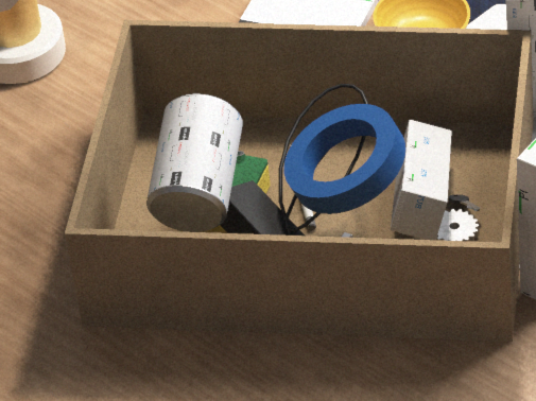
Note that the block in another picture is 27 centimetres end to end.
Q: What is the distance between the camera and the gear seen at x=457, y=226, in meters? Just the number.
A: 2.51
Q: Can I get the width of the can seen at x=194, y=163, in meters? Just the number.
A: 0.07
